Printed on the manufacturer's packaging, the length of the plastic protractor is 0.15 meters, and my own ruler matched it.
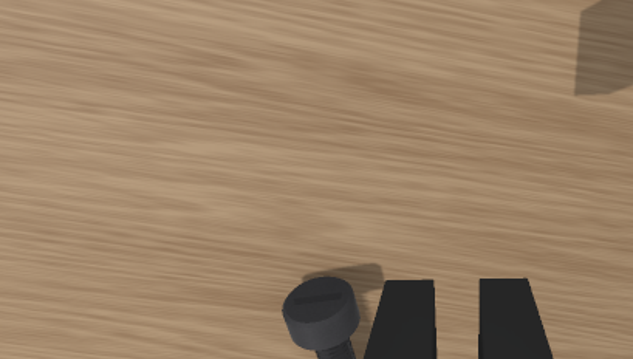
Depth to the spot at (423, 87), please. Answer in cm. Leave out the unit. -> 16.5
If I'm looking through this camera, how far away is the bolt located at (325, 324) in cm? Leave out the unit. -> 18.5
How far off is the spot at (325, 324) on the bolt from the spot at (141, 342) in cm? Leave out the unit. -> 6.4
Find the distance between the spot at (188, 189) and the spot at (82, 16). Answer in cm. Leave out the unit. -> 4.7
